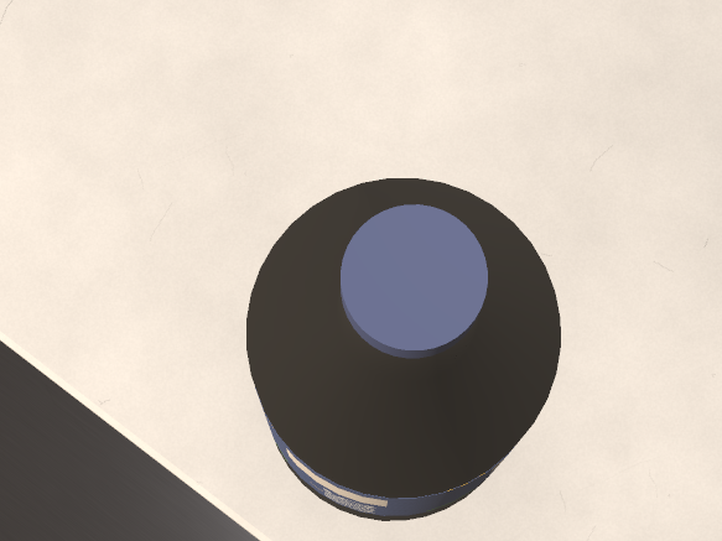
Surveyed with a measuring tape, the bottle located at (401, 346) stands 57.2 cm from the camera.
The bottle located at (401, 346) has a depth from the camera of 57.2 cm.
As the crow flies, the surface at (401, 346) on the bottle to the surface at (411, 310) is 0.7 cm.
